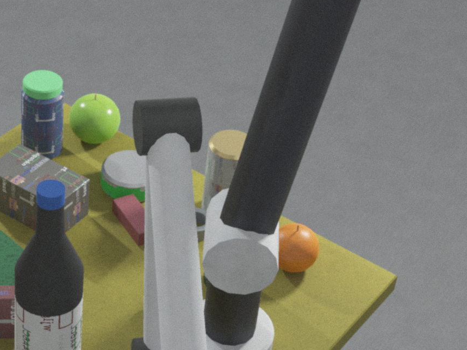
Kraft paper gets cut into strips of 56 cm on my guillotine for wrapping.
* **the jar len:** 12 cm
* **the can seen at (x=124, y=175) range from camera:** 175 cm
